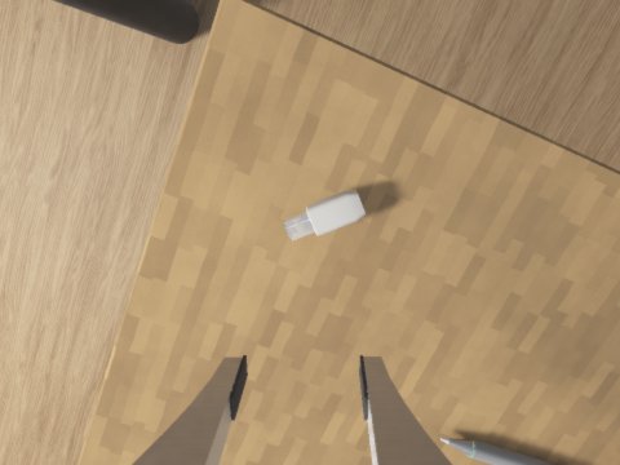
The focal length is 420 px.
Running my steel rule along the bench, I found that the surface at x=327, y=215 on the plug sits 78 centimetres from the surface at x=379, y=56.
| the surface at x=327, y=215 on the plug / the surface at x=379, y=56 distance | 78 centimetres. |
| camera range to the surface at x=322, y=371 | 28.5 centimetres. |
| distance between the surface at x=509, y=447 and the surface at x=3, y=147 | 114.5 centimetres. |
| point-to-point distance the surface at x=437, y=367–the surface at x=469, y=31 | 83.7 centimetres. |
